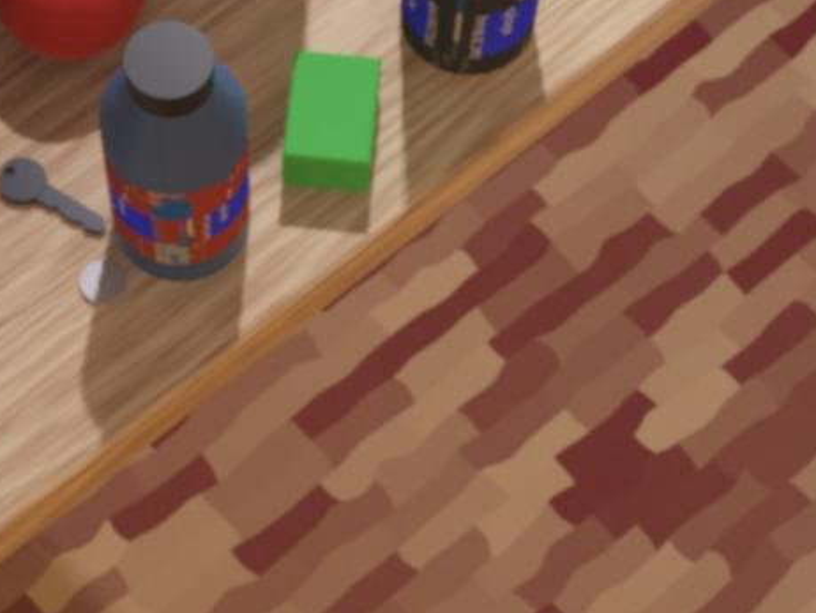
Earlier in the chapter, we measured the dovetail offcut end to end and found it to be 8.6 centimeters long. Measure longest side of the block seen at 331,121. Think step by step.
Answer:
Distance from the camera ≈ 90.2 cm
Edges: (323, 188), (337, 55)
Apparent size = √((337 - 323)² + (188 - 55)²) = 134 px
Focal length ≈ 2380 px
True size = distance from the camera · apparent size / focal length = 90.2 · 134 / 2380 = 5.1 cm
